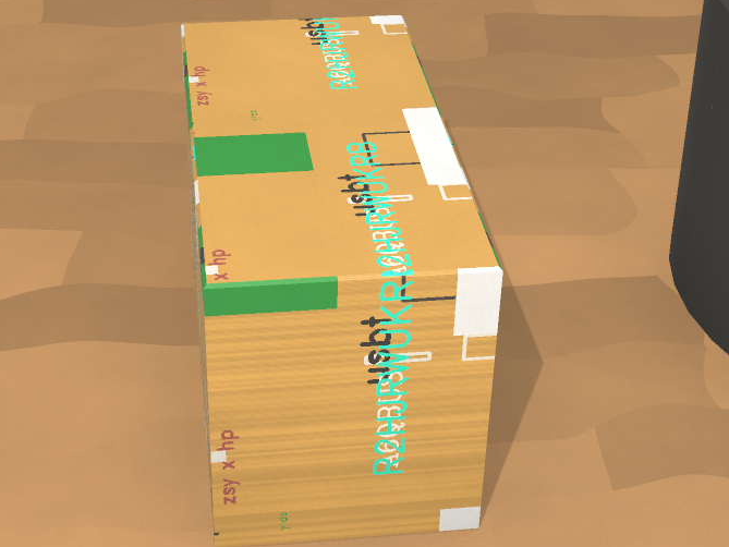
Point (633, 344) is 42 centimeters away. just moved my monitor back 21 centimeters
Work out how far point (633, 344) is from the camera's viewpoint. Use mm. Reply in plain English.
Using the given value, 420 mm.
